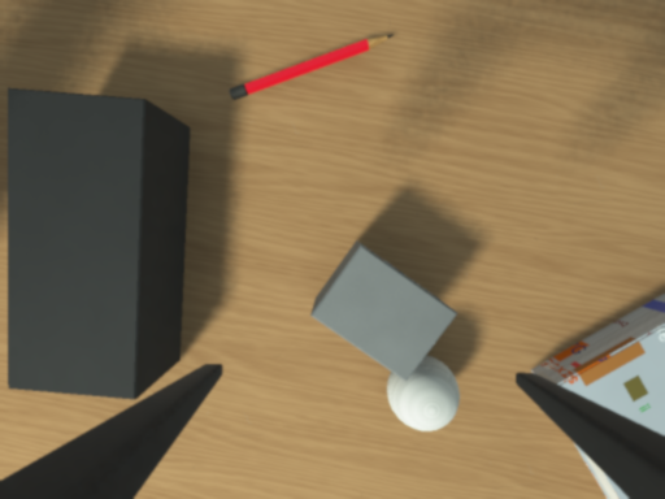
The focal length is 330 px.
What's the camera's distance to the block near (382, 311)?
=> That's 7 inches.
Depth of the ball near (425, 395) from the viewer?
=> Around 7.2 inches.
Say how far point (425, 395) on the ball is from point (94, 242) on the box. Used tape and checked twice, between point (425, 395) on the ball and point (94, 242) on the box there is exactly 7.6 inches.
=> 7.6 inches
